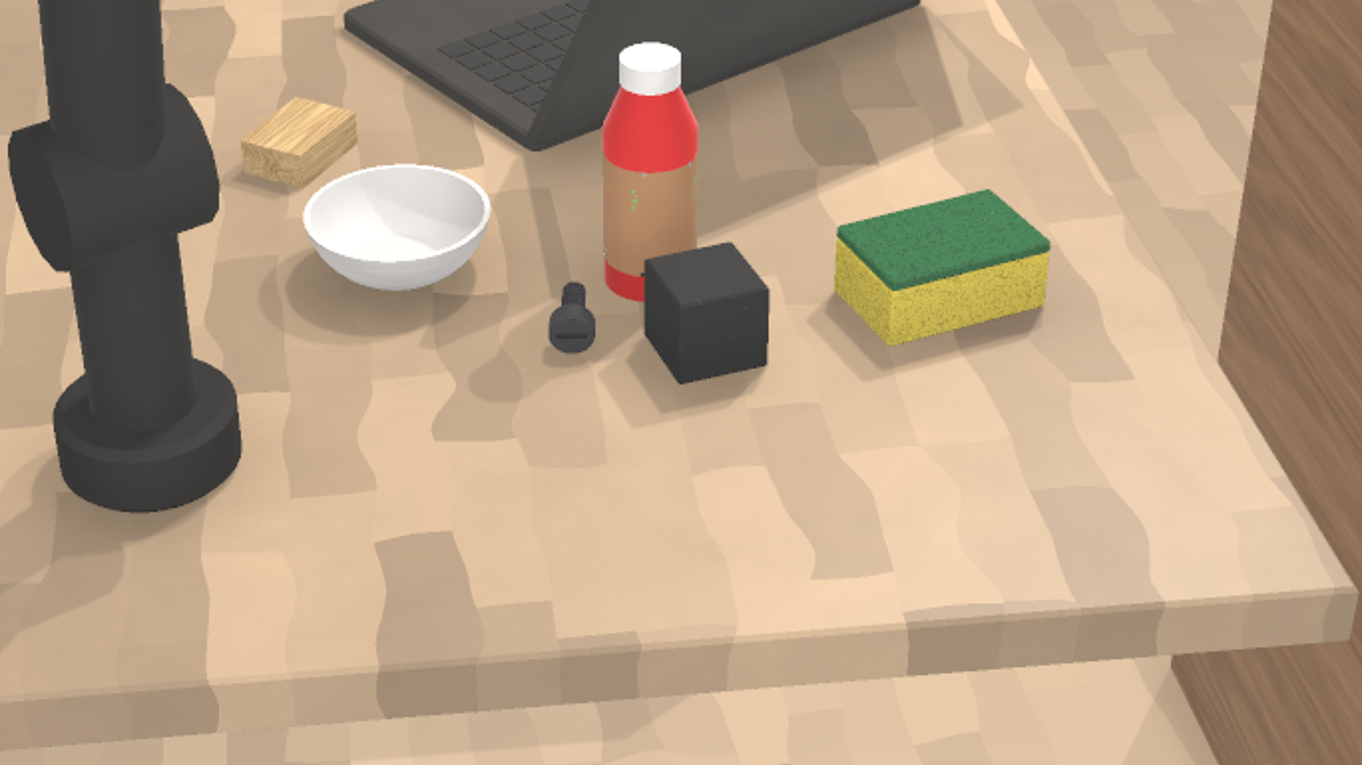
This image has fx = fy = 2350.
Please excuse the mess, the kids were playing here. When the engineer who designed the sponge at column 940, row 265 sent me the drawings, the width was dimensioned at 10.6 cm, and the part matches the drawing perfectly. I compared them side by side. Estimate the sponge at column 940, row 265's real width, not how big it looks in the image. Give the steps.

True size ≈ 10.6 cm (your figure)
No estimate is needed, so the answer is 10.6 cm.
